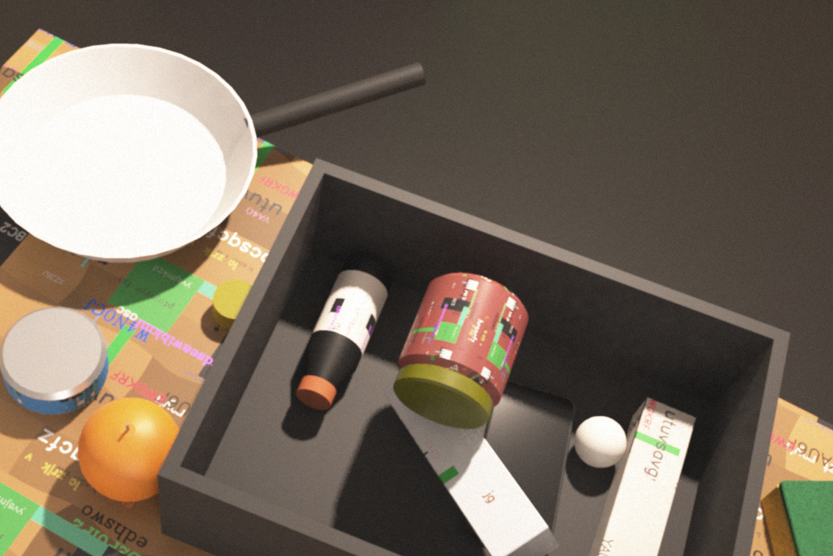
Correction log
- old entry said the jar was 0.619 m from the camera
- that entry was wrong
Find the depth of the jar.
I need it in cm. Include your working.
Real size ≈ 7.9 cm
Edge pixels: (410, 331), (510, 368)
Size in the image = √((510 − 410)² + (368 − 331)²) = 107 px
Focal length ≈ 1130 px
Depth = focal length × real size ÷ size in the image = 1130 × 7.9 ÷ 107 = 83.4 cm
